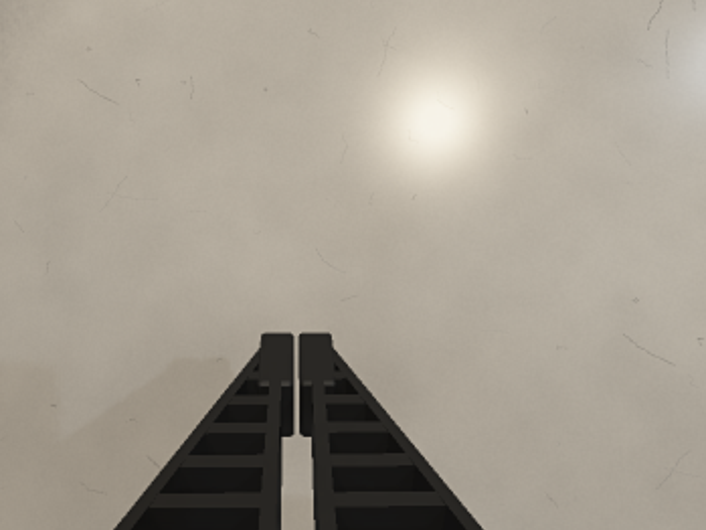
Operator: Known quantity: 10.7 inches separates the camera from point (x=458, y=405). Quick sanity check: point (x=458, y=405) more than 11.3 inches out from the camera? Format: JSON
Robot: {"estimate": false}
